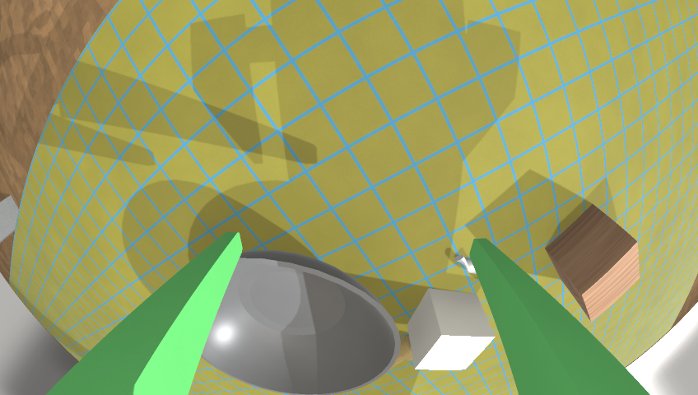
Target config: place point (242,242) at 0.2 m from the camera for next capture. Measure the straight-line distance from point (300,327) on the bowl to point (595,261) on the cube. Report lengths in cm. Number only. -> 20.3
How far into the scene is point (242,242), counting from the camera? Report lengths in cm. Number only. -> 16
